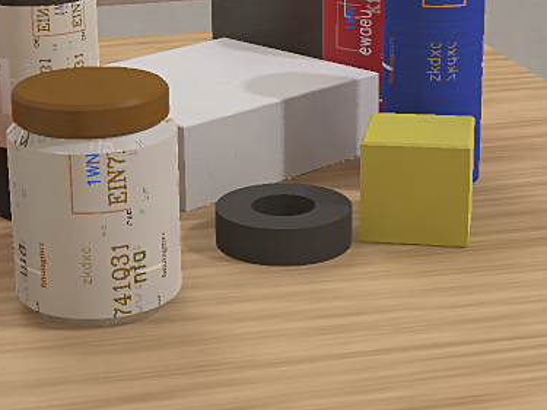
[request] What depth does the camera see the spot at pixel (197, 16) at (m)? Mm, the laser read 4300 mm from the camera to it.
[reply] 4.3 meters
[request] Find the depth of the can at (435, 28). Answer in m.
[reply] 0.634 meters
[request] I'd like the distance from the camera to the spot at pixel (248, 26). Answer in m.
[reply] 0.778 meters
